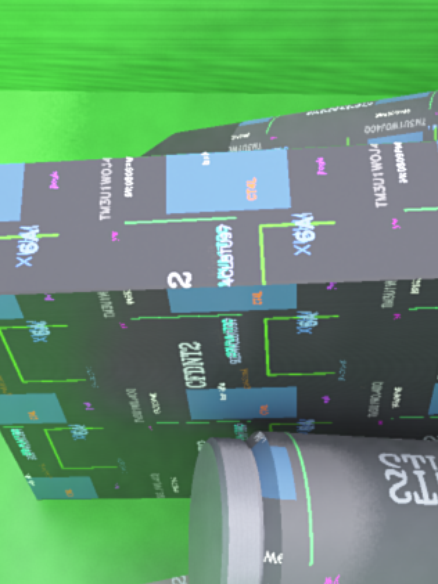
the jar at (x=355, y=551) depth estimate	42.7 cm.
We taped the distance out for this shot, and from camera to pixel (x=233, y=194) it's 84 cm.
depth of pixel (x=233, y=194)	84 cm.
